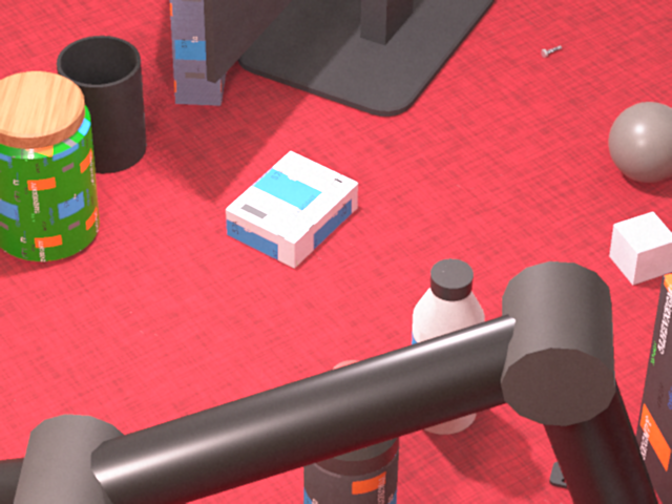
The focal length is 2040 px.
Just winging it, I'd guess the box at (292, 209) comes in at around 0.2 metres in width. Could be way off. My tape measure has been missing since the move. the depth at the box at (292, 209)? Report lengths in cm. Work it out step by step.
Actual size ≈ 9.3 cm
Opposite edges: (252, 246), (331, 170)
Size in the image = √((331 − 252)² + (246 − 170)²) = 110 px
Depth = focal length × actual size / size in the image = 2040 × 9.3 / 110 = 172.5 cm
